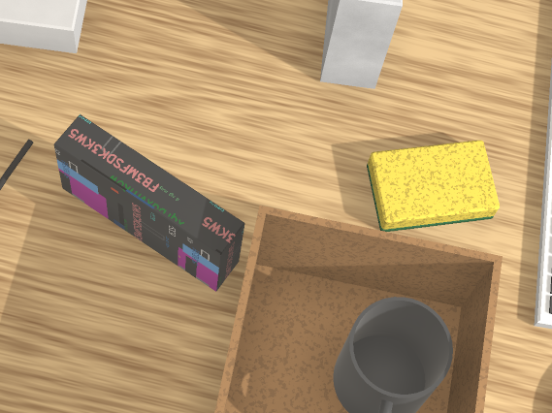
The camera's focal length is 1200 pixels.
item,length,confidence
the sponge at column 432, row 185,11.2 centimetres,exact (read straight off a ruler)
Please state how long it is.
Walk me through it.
Real size: about 11.2 cm, as given
There's nothing to calculate: the length is 11.2 cm.
